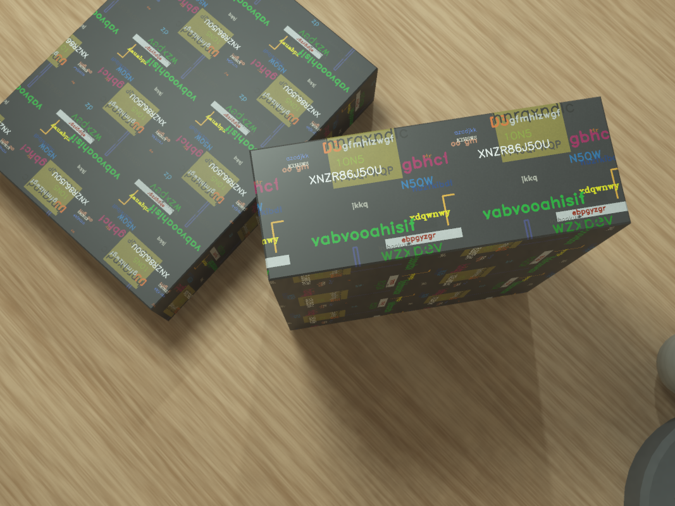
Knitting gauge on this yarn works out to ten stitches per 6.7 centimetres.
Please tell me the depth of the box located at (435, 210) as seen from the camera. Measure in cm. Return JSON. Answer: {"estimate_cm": 36.1}
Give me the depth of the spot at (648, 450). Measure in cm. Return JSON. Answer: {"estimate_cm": 51.3}
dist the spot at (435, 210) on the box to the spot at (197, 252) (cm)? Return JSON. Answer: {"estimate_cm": 18.9}
